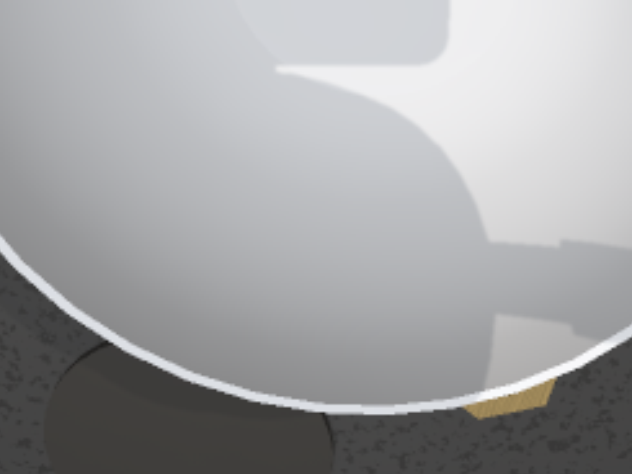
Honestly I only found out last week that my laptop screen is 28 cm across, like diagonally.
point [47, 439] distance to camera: 40.6 cm
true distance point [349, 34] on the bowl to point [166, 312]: 9.1 cm
